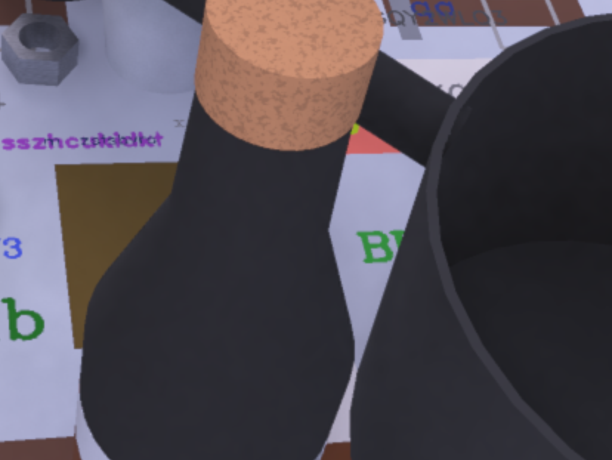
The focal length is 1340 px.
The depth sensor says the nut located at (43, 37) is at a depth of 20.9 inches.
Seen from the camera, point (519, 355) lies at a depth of 18.7 inches.
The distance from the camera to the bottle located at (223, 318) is 10.2 inches.
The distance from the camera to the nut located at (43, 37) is 20.9 inches.
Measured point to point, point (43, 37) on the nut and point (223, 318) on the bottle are 11.9 inches apart.
